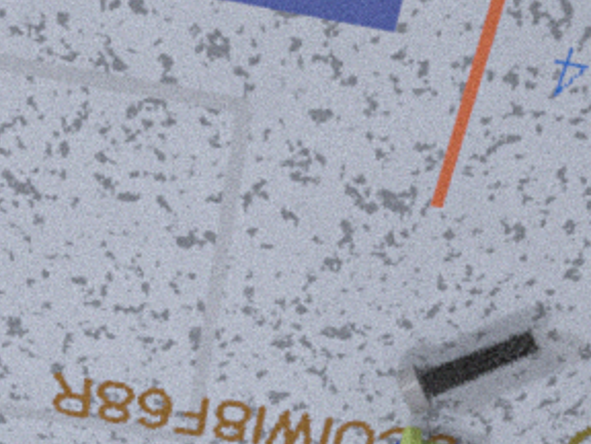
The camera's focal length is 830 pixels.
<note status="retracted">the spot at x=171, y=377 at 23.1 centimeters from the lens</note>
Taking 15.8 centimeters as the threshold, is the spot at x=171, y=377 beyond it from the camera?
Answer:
Yes
